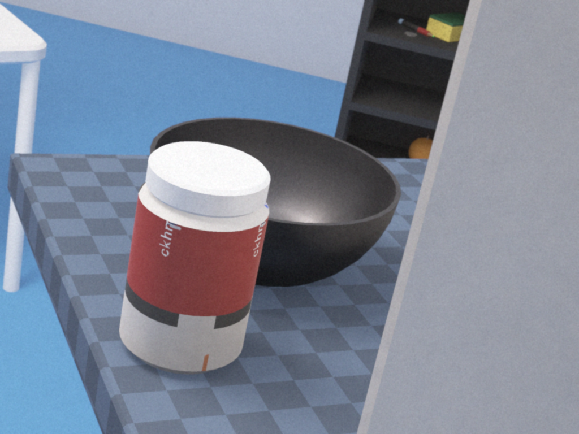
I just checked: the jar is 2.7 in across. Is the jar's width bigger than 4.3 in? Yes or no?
No
